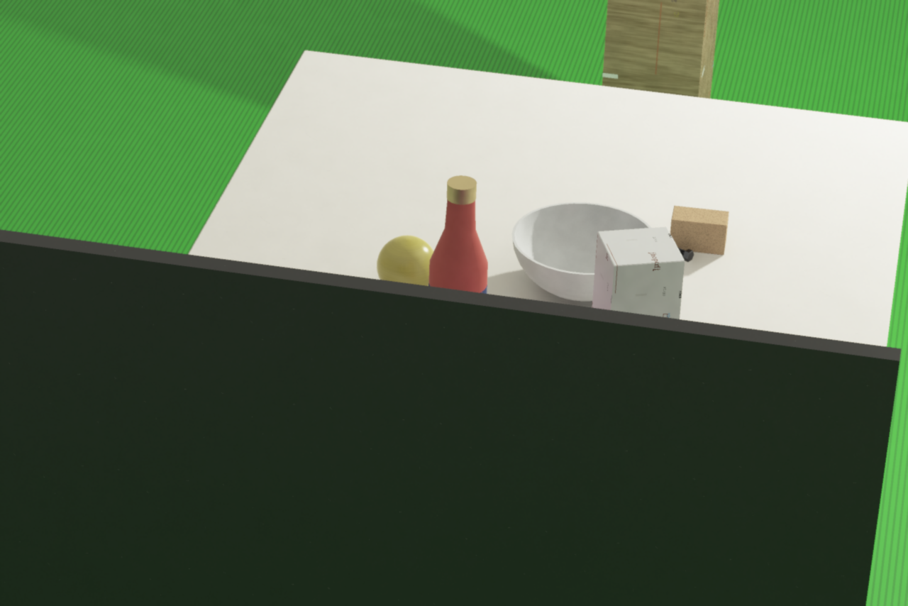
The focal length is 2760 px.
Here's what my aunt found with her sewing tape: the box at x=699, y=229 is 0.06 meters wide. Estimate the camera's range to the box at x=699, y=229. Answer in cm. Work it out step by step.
Physical size = 6.0 cm (your figure)
Edge pixels: (670, 227), (726, 233)
Apparent size = sqrt((726 - 670)**2 + (233 - 227)**2) = 56 px
Distance = focal length * physical size / apparent size = 2760 * 6.0 / 56 = 295.7 cm
